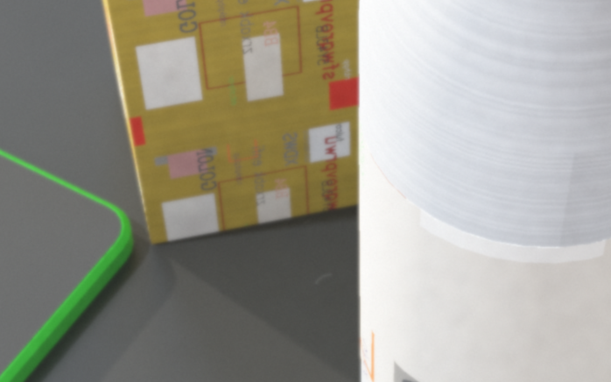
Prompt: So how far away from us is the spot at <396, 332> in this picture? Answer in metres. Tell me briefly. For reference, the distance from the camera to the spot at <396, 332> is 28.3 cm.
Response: The camera is 0.283 m from the spot at <396, 332>.

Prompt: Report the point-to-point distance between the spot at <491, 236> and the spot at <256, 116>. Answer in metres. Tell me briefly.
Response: Straight line: 0.128 m.

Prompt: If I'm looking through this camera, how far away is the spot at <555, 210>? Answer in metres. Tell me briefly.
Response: That's 0.237 m.

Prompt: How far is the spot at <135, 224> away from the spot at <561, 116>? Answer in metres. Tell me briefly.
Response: It comes to 0.191 m.

